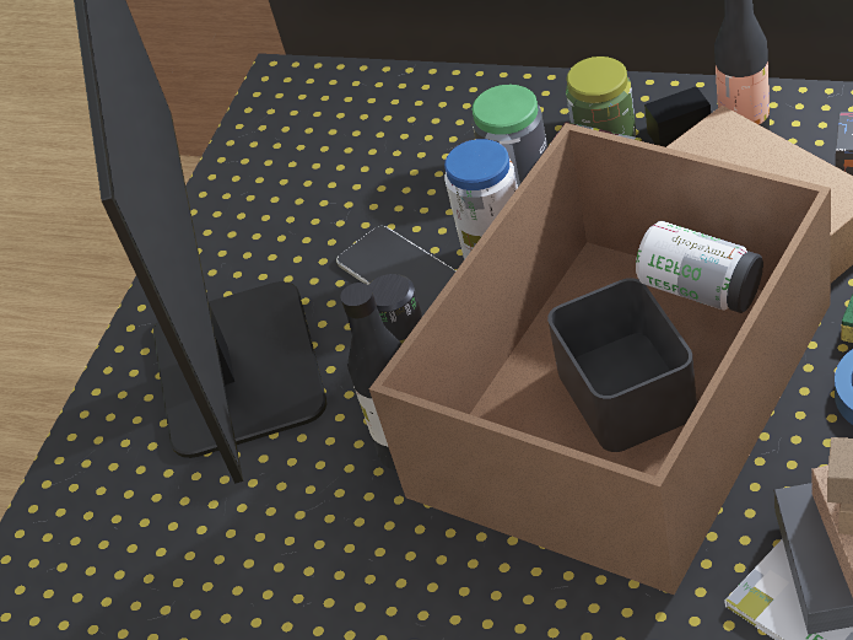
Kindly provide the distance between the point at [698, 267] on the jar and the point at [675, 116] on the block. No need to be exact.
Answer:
About 0.4 metres apart.
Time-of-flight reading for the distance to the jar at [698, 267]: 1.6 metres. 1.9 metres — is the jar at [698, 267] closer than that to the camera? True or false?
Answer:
true
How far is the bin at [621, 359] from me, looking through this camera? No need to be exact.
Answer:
Depth: 1.7 metres.
